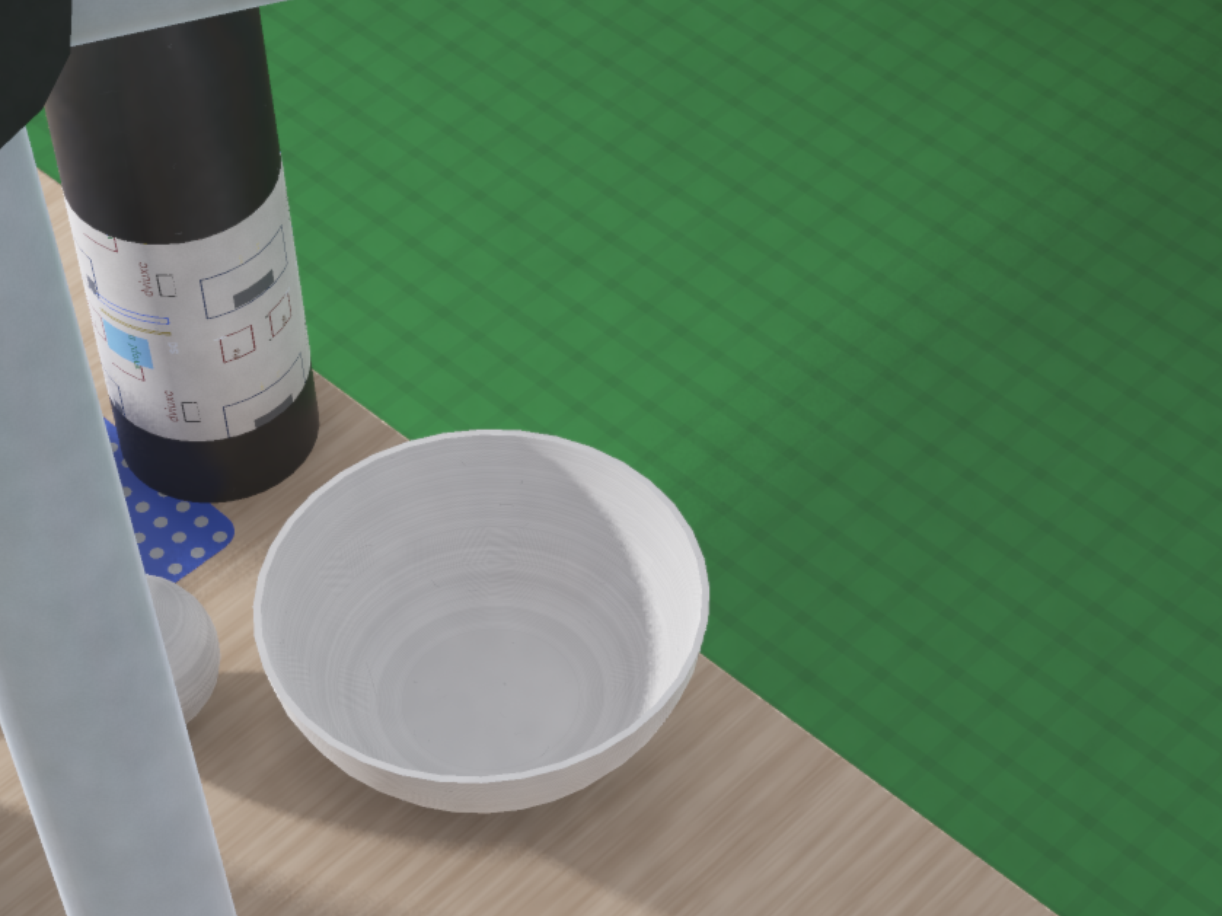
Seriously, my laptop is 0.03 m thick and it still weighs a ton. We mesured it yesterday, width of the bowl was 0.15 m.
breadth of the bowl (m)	0.15
